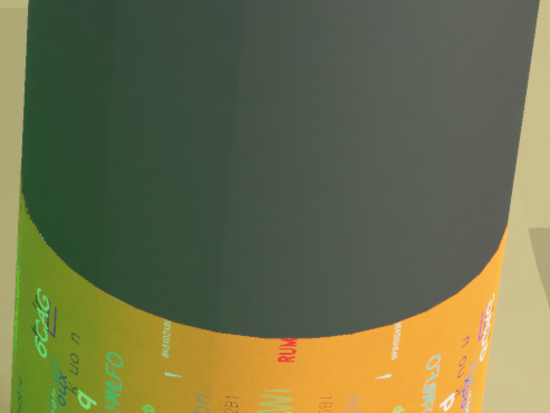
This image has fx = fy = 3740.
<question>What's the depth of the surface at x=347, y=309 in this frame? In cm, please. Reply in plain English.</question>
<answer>The surface at x=347, y=309 is at a depth of 63.7 cm.</answer>
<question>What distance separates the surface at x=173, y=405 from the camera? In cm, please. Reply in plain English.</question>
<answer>The distance from the camera to the surface at x=173, y=405 is 65 cm.</answer>
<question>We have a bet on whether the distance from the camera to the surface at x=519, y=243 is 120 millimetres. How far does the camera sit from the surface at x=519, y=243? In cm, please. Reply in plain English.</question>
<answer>The surface at x=519, y=243 is at a depth of 91.9 cm.</answer>
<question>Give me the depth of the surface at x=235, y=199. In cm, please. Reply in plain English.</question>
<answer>The z-distance from the camera to the surface at x=235, y=199 is 62 cm.</answer>
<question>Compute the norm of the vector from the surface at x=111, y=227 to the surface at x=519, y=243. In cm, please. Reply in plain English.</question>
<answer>A string stretched from the surface at x=111, y=227 to the surface at x=519, y=243 would measure 29.6 cm.</answer>
